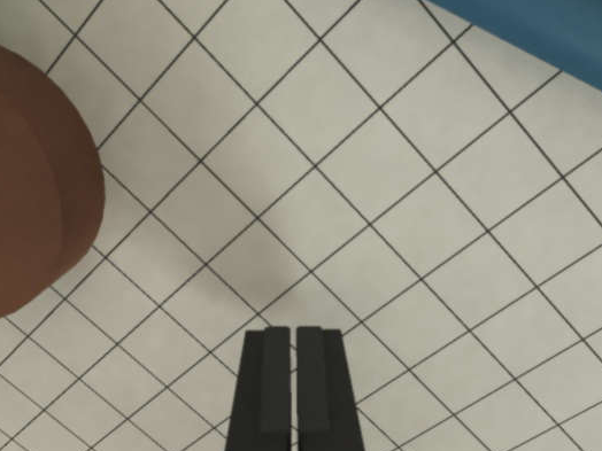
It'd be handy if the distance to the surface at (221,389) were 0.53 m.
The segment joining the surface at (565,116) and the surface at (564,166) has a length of 0.011 m.
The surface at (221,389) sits 0.133 m from the camera.
